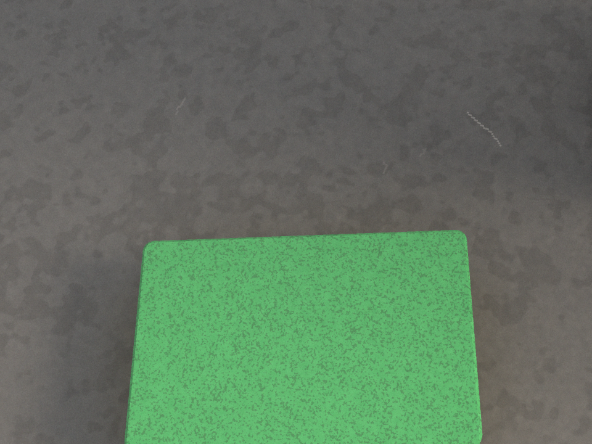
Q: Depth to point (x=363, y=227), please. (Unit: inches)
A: Approx. 12.6 inches
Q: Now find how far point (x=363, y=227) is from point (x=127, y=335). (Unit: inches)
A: Approx. 3.8 inches
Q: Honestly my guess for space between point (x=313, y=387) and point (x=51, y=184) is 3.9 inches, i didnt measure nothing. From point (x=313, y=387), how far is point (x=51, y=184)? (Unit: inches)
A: Approx. 5.7 inches
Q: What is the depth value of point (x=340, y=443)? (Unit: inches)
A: Approx. 10.1 inches
